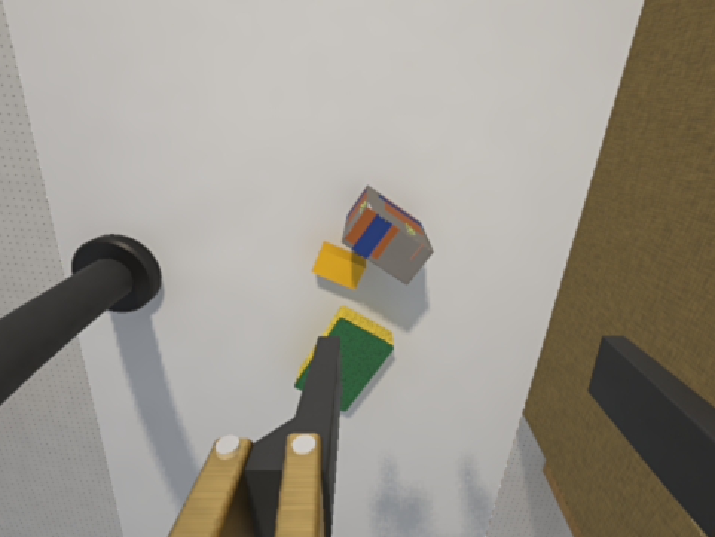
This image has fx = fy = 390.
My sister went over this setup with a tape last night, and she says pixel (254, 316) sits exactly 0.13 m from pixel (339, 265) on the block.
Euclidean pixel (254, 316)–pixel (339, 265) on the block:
0.13 m
